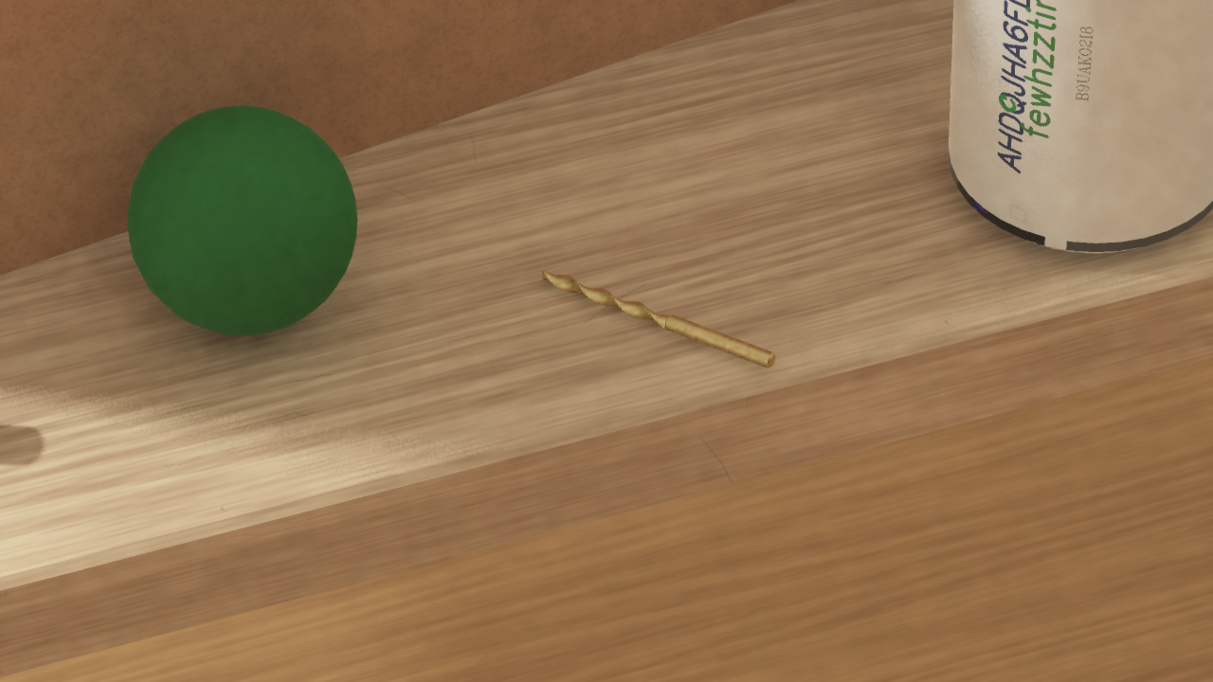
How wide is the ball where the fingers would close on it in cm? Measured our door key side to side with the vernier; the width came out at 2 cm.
5
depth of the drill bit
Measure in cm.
91.3
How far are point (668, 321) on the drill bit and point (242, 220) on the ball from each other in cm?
9.9
